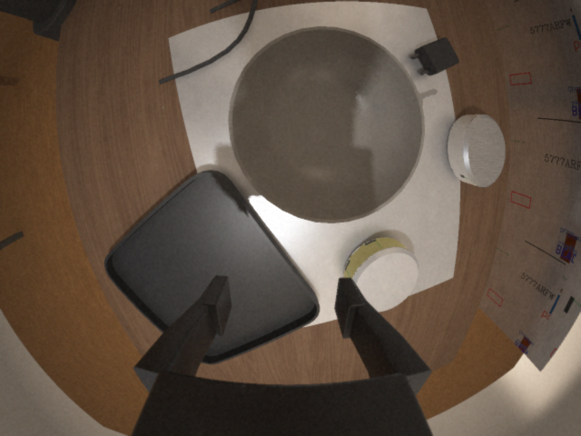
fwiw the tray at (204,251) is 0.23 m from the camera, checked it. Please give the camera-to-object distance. 0.23 m.
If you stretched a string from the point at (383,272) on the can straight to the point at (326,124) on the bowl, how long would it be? 0.153 m.
